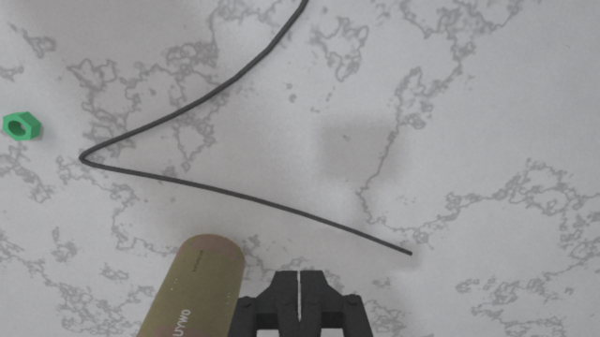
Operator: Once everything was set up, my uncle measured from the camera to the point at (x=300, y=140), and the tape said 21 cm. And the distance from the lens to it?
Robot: 21 cm
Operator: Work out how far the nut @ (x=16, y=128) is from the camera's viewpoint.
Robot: 20 cm
